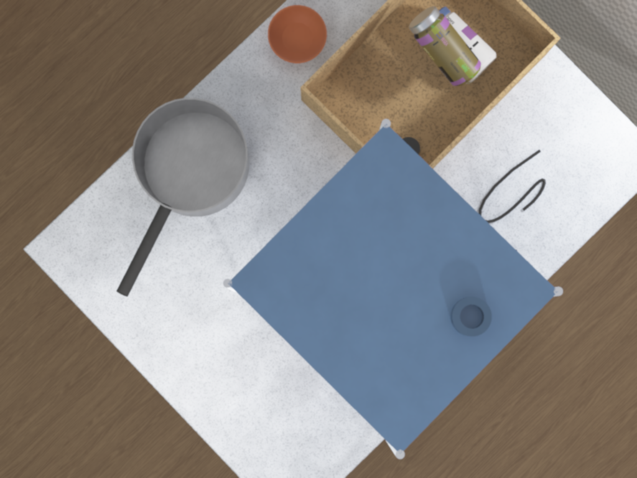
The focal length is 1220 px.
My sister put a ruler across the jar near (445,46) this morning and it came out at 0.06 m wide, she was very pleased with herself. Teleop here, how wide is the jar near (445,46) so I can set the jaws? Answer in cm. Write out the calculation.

Actual size: about 6.0 cm, as given
So the width is 6.0 cm.
